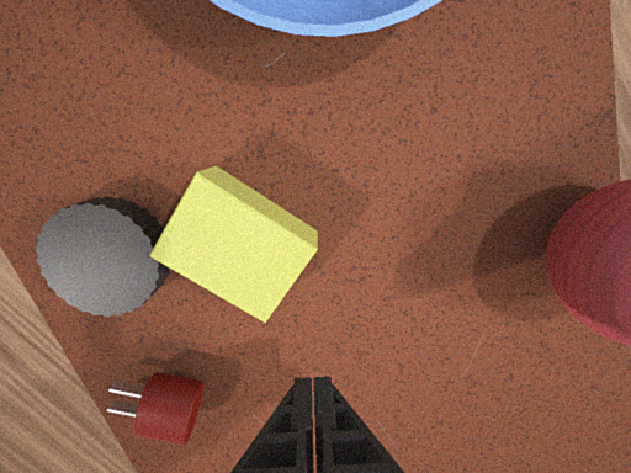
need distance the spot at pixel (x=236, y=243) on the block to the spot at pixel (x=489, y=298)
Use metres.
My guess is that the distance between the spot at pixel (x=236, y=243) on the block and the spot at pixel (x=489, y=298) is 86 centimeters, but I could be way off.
0.13 m

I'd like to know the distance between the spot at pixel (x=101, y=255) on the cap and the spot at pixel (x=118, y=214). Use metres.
0.021 m

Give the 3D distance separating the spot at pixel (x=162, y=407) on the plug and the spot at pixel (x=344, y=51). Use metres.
0.183 m

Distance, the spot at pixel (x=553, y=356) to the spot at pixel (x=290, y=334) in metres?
0.142 m

